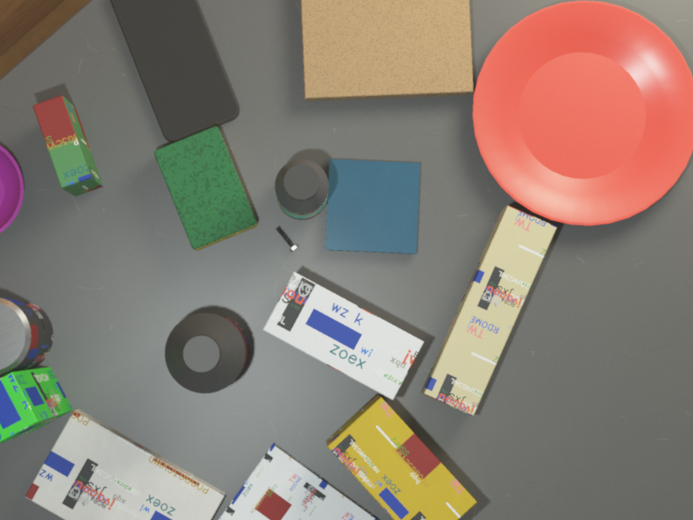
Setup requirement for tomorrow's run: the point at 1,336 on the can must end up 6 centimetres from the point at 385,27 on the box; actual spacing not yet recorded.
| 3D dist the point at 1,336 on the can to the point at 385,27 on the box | 44 centimetres |
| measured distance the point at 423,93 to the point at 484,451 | 33 centimetres |
